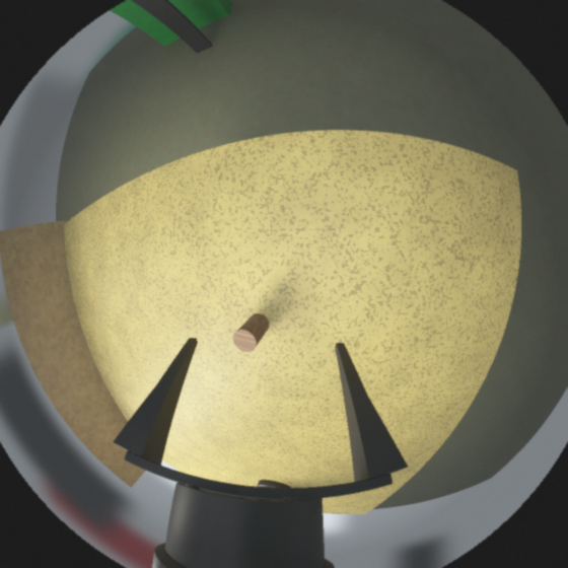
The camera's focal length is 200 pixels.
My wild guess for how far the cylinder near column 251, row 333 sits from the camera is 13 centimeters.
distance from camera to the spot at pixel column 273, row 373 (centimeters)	22.4
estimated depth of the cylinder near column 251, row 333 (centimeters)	17
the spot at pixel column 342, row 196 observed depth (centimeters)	16
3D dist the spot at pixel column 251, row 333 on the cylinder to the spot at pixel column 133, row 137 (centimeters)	207.2
